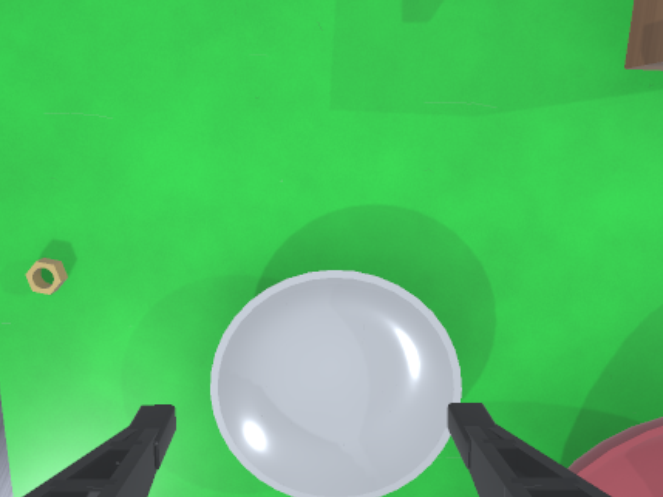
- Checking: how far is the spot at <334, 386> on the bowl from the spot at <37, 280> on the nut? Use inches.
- 5.2 inches
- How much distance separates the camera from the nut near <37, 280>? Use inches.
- 8.5 inches
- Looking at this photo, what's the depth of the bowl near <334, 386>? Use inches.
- 9.1 inches
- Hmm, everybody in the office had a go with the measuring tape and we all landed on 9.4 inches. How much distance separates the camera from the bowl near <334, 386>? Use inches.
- 9.4 inches
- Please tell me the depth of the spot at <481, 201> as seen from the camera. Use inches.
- 8.9 inches
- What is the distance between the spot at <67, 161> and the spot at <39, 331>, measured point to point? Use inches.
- 3 inches
